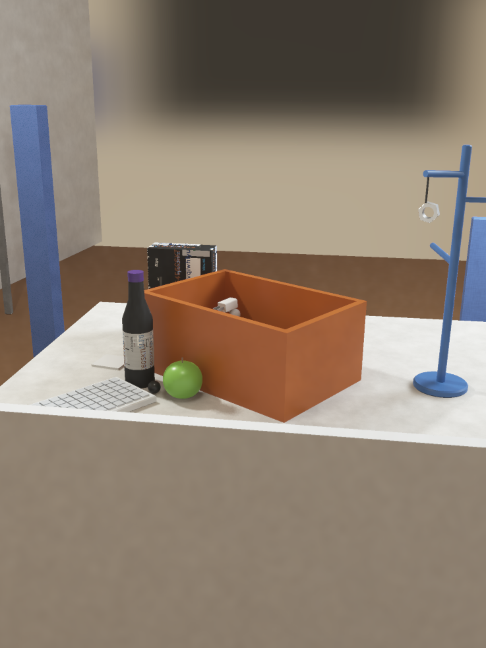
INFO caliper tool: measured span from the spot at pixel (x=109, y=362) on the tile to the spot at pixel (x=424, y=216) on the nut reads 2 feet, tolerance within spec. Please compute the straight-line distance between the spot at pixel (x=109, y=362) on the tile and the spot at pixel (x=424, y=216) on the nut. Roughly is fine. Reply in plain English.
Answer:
Straight line: 2 feet.
